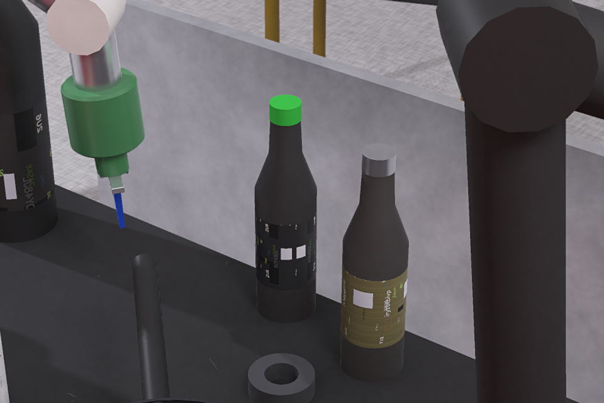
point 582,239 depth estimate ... 149 cm
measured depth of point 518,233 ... 74 cm
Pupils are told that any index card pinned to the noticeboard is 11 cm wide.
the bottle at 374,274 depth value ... 128 cm
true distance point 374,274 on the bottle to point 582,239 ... 31 cm
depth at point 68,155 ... 300 cm
